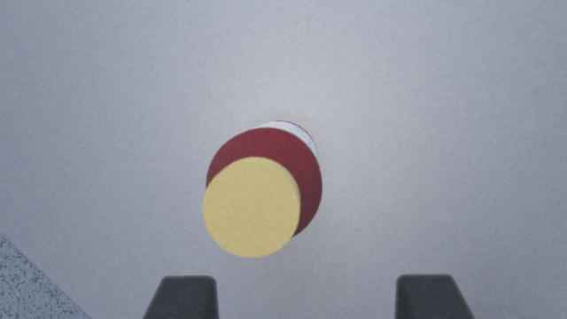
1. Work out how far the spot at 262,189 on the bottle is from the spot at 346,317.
17.6 cm
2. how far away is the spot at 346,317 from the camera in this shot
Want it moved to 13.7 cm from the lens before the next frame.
29.8 cm
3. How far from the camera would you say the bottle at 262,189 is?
15.1 cm
